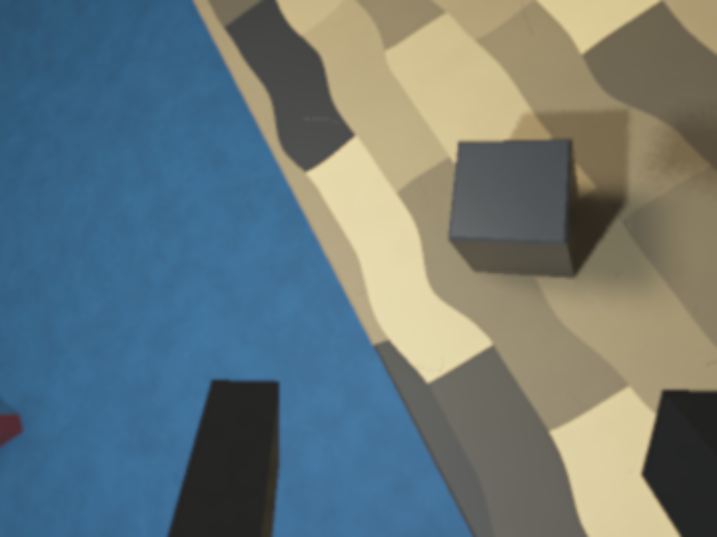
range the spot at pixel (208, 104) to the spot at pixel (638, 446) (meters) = 1.187
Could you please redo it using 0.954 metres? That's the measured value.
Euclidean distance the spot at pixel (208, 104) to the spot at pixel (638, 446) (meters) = 0.954
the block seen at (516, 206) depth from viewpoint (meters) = 0.232
